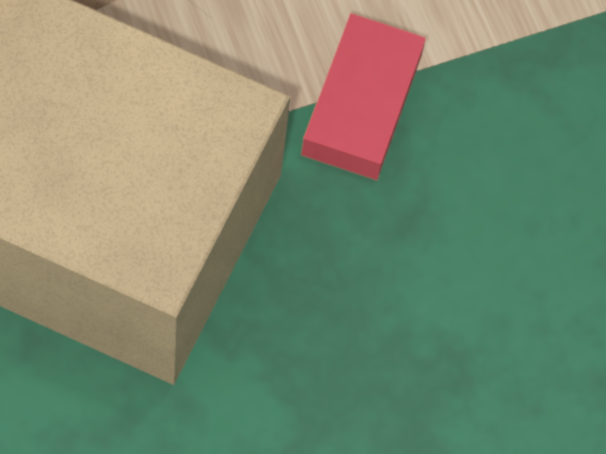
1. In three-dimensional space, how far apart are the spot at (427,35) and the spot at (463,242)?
7.3 centimetres
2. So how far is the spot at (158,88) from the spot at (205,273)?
5.7 centimetres
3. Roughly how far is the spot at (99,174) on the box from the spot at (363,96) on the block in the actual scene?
10.7 centimetres
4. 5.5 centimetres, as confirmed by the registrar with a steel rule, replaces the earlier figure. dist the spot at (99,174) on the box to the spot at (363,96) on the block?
5.5 centimetres
